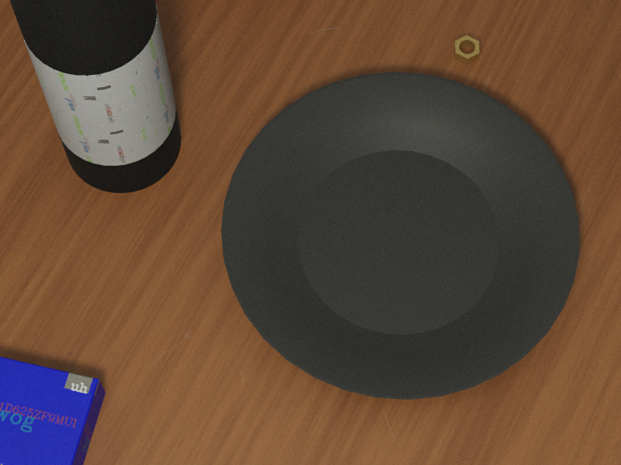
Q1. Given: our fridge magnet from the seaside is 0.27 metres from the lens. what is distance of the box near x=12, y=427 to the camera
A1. 0.807 metres

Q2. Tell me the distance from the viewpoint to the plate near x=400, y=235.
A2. 0.882 metres

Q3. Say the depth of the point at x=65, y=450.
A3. 0.801 metres

